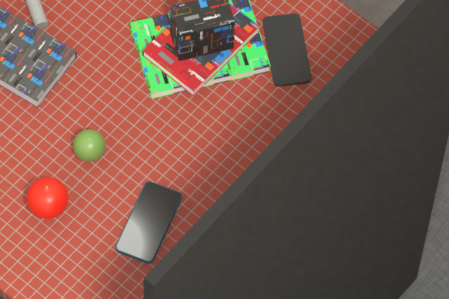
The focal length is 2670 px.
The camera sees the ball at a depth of 461 cm.
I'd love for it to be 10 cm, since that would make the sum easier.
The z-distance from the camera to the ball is 461 cm.
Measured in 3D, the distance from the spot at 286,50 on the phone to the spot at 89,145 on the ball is 41 cm.
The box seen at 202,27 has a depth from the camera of 463 cm.
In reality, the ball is 5 cm wide.
